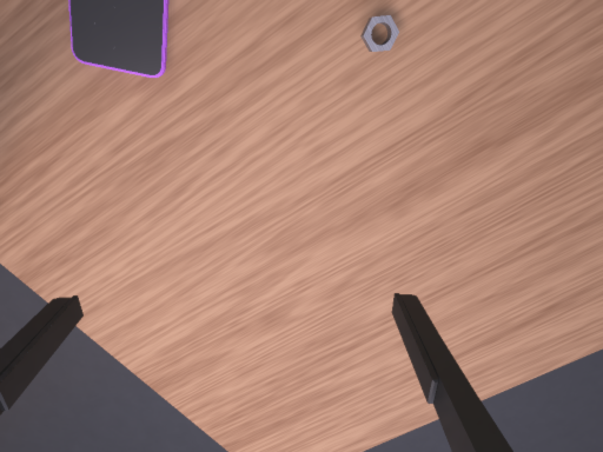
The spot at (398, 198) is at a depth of 15 in.
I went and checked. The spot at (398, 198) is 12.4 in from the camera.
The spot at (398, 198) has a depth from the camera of 12.4 in.
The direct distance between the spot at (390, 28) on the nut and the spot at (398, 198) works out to 5.1 in.
